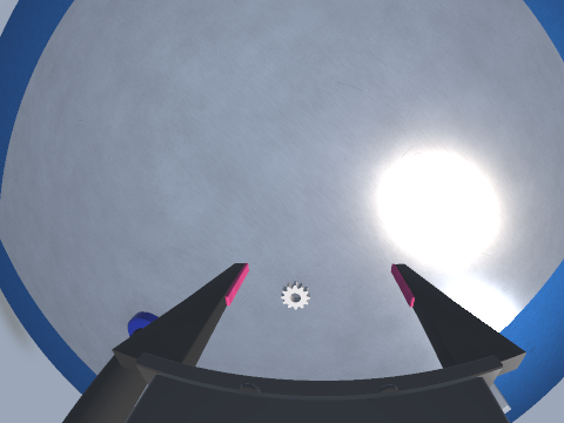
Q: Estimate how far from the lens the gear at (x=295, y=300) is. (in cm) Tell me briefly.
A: I'd say 26.4 centimeters.
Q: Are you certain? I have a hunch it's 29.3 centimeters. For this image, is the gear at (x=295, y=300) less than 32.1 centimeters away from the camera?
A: yes
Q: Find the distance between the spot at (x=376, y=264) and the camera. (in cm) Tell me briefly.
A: Maybe 24.8 centimeters.
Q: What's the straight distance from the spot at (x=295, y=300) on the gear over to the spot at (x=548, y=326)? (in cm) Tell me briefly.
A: I'd say 255.2 centimeters.
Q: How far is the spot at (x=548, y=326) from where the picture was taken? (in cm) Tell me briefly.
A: I'd estimate 104.5 centimeters.
